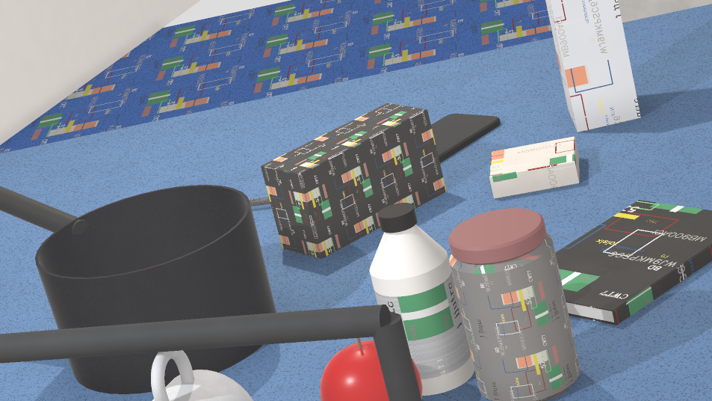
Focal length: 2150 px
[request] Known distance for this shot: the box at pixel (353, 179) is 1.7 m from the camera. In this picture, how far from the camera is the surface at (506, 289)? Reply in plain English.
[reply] The camera sees the surface at (506, 289) at a depth of 1.34 m.
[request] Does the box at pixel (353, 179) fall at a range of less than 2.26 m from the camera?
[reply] yes
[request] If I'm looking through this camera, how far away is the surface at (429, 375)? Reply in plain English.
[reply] Along the camera's viewing axis, the surface at (429, 375) is 1.42 m out.
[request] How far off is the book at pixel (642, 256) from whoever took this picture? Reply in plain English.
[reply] Relative to the camera, the book at pixel (642, 256) sits at a depth of 1.52 m.
